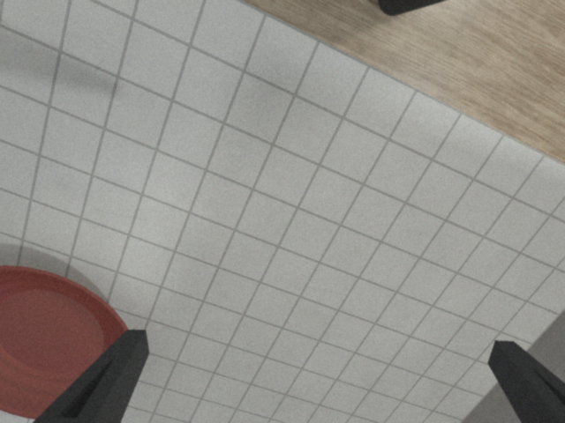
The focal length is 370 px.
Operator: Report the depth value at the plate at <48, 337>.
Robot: 0.29 m
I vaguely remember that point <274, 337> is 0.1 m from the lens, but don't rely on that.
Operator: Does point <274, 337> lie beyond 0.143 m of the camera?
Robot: yes
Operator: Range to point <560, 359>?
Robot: 0.422 m
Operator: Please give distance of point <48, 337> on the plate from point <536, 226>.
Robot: 0.38 m
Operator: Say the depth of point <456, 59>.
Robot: 1.056 m
